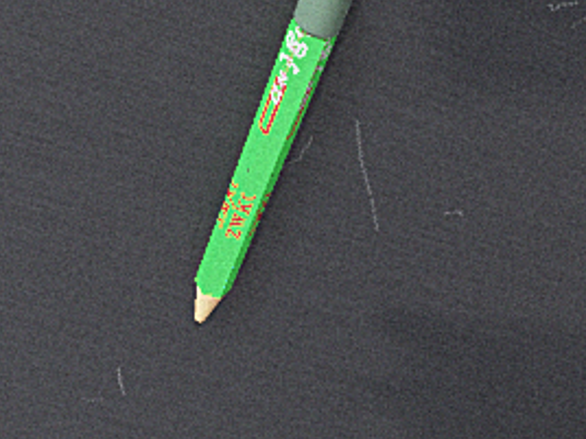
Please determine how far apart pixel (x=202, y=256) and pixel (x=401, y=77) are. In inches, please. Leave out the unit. 3
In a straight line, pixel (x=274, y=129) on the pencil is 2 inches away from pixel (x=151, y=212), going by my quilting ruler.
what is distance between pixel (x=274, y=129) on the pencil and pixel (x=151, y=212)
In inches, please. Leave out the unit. 2
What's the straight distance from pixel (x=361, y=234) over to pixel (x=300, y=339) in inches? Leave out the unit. 2
